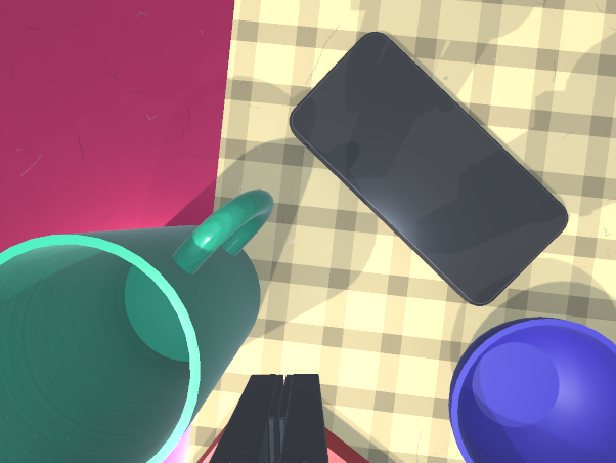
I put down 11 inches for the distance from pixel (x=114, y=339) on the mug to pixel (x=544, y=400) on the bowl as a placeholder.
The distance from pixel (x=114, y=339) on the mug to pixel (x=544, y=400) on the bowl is 9 inches.
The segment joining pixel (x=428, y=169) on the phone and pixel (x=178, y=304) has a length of 6 inches.
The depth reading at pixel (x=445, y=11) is 9 inches.
